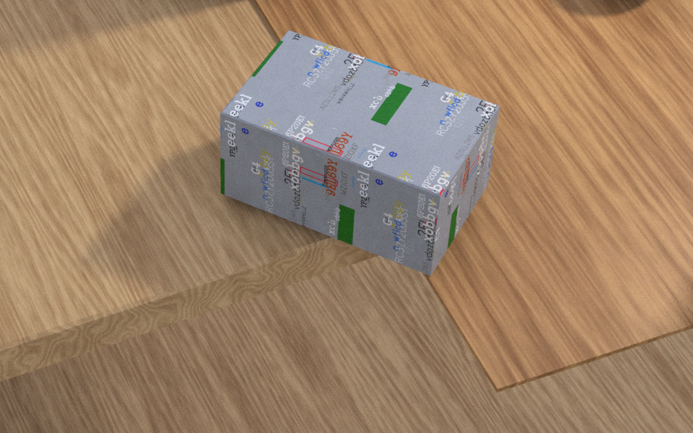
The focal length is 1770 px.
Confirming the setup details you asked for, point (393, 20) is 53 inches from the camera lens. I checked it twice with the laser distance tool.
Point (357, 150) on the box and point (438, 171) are 2.1 inches apart.
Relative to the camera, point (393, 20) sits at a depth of 53 inches.
